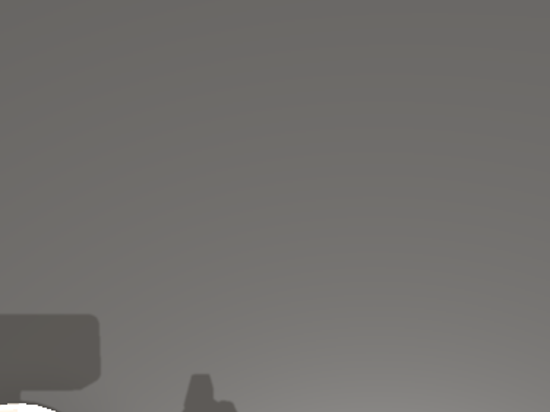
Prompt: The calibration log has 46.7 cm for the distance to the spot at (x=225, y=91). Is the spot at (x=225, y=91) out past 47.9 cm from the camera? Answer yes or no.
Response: No

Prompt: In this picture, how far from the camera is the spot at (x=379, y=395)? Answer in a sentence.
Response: The camera is 36.9 cm from the spot at (x=379, y=395).

